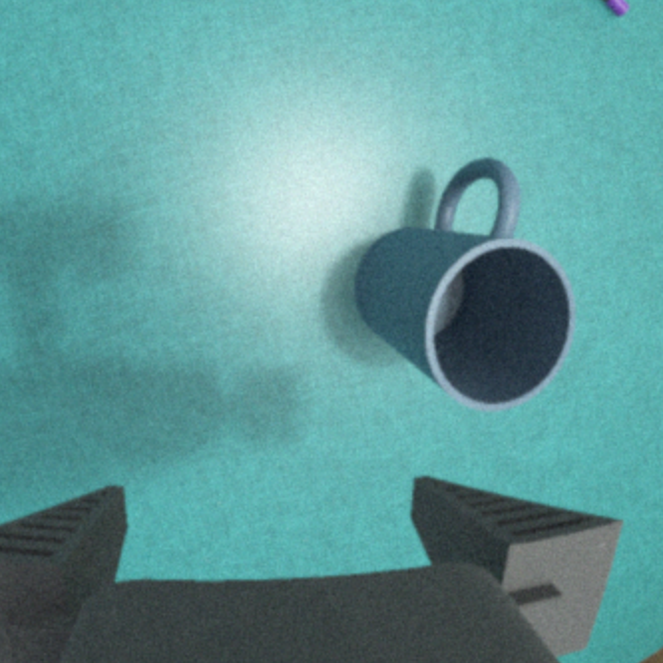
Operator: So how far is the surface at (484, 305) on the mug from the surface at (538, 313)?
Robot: 5.4cm
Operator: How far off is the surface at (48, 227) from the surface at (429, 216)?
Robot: 21.5cm
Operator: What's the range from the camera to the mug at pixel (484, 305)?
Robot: 29.3cm
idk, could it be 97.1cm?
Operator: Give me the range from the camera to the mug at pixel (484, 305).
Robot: 29.3cm
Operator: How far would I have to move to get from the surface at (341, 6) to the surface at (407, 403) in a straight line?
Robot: 23.6cm
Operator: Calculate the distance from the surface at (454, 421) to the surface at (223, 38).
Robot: 26.5cm
